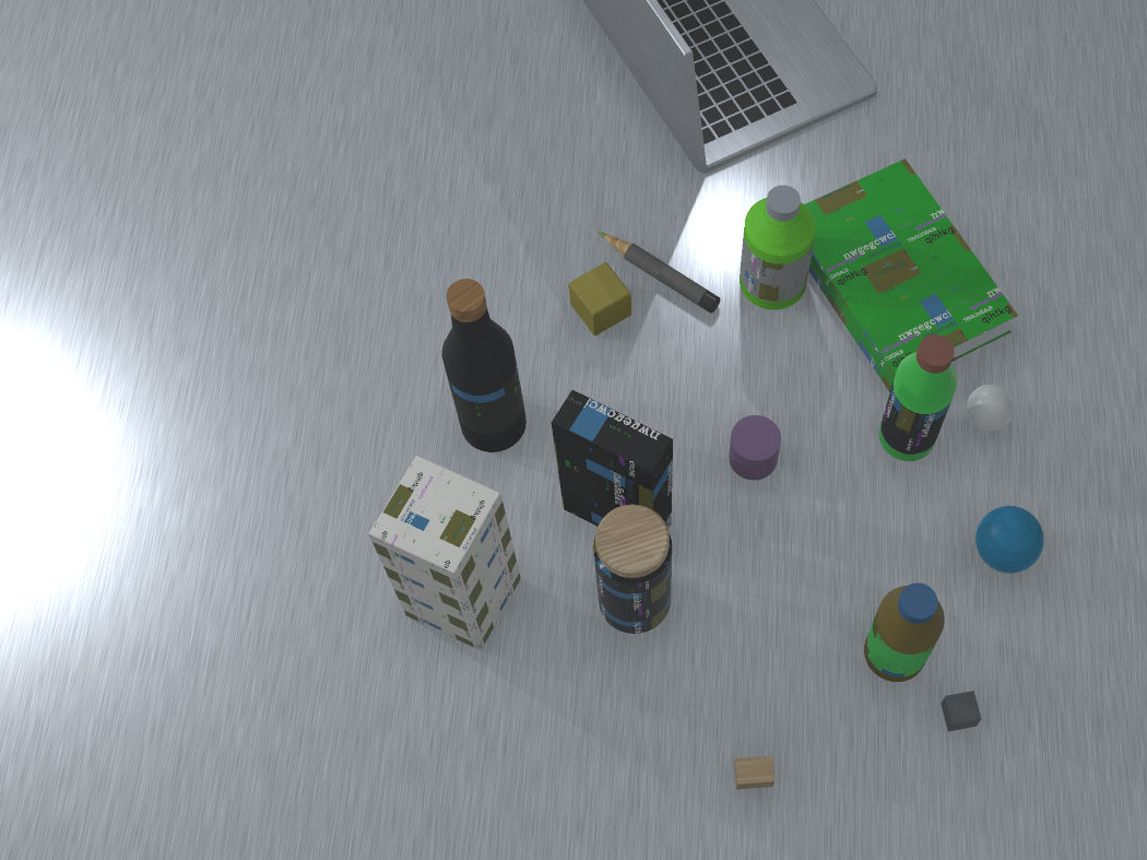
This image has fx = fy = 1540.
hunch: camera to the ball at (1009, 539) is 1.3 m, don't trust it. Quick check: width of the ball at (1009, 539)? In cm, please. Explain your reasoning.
Depth: about 133.5 cm
Edge pixels: (976, 539), (1043, 539)
Size in the image = 1043 - 976 = 67 px
Actual size = depth * size in the image / focal length = 133.5 * 67 / 1540 = 5.8 cm
